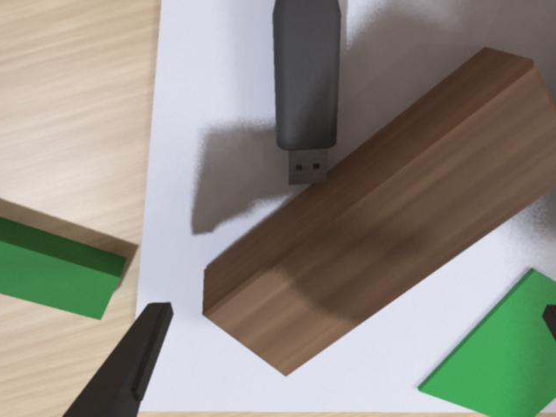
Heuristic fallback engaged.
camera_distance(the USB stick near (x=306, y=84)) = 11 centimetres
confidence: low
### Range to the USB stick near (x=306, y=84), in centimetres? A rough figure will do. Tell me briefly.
The depth is 12 centimetres.

